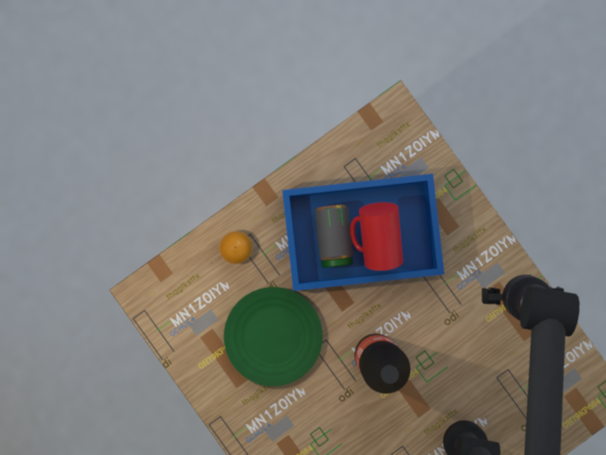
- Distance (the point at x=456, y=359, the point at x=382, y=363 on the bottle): 0.33 meters
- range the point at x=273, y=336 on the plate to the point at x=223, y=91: 1.03 meters
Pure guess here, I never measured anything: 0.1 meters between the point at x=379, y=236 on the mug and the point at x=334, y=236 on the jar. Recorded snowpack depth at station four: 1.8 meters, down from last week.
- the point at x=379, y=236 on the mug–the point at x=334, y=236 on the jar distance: 0.11 meters
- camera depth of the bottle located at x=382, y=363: 1.64 meters
